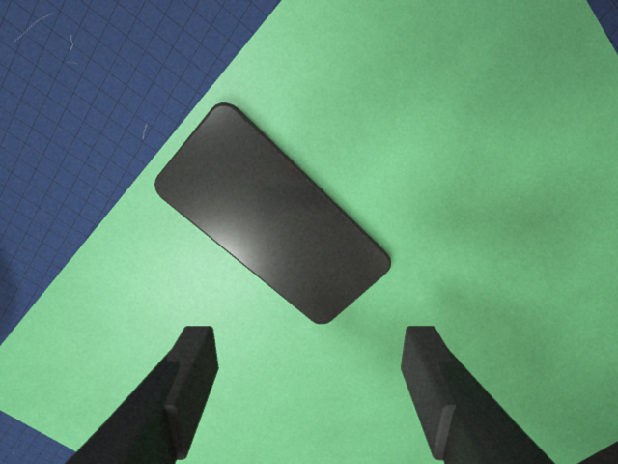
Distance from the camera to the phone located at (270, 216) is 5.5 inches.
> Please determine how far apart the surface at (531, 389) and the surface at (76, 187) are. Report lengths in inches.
10.9
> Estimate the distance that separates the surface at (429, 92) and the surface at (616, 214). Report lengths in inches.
4.5
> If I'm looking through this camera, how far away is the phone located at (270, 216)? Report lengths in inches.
5.5
